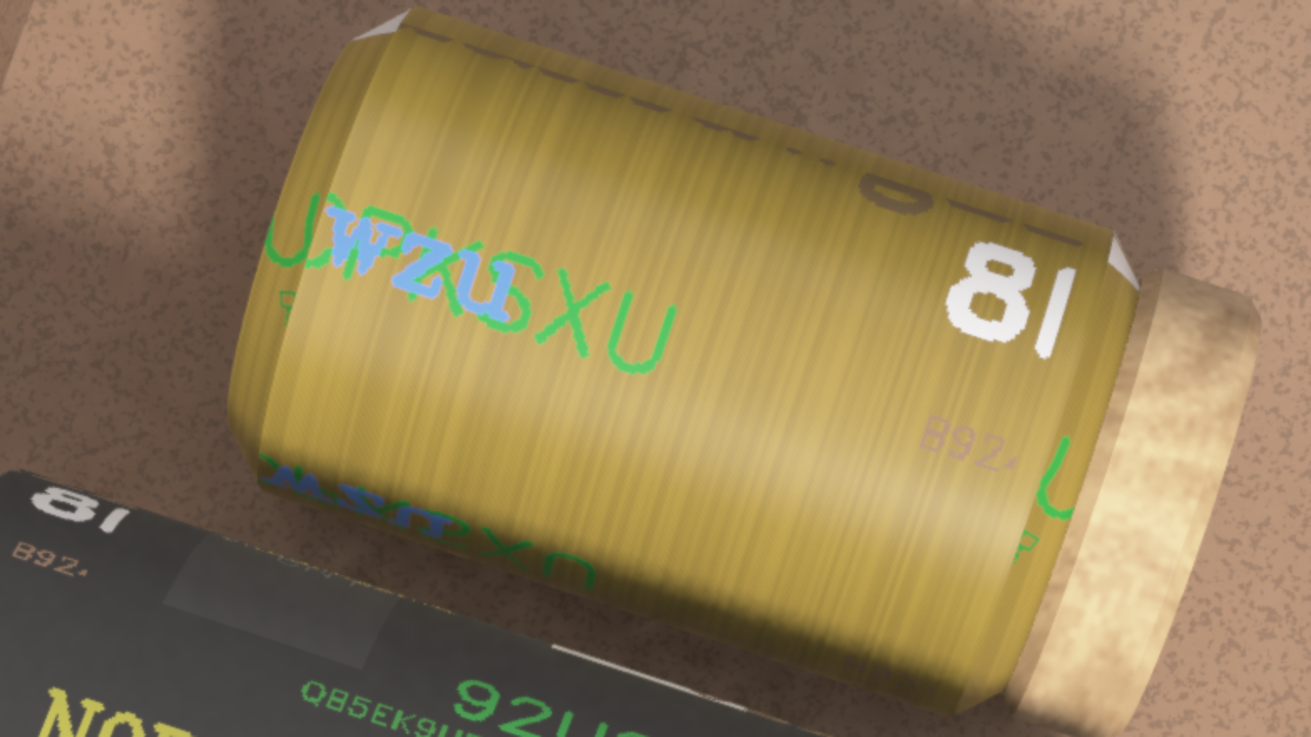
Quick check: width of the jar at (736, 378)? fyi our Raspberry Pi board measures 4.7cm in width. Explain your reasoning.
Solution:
Distance ~ 56.2 cm
Opposite edges: (657, 620), (817, 136)
Size in the image = sqrt((817 - 657)**2 + (620 - 136)**2) = 510 px
Focal length ~ 4700 px
Physical size = distance * size in the image / focal length = 56.2 * 510 / 4700 = 6.1 cm
